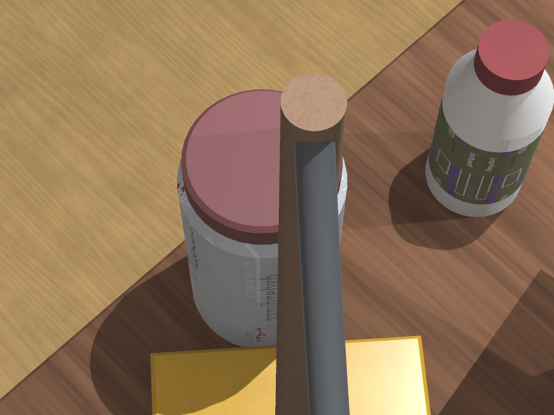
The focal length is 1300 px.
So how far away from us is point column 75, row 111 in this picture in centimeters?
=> 149.9
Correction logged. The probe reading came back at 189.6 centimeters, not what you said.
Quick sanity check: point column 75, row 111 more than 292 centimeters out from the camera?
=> No
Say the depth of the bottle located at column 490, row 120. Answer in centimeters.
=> 71.7
